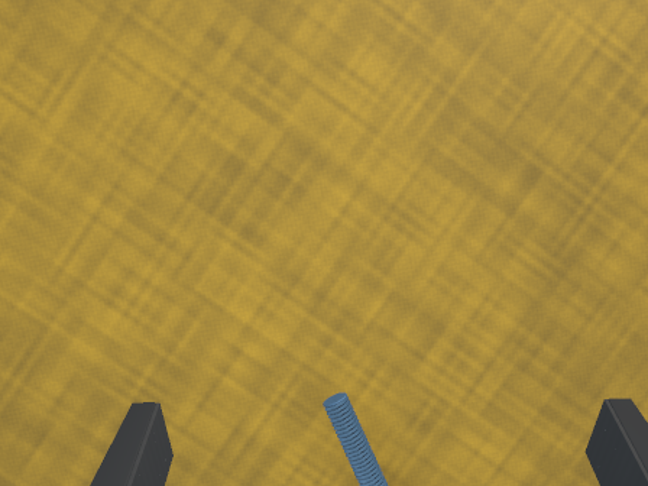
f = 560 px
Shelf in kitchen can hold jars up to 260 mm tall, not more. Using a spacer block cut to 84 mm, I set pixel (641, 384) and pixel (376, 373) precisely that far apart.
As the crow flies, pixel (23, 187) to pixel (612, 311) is 181 mm.
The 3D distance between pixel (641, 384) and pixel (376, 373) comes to 84 mm.
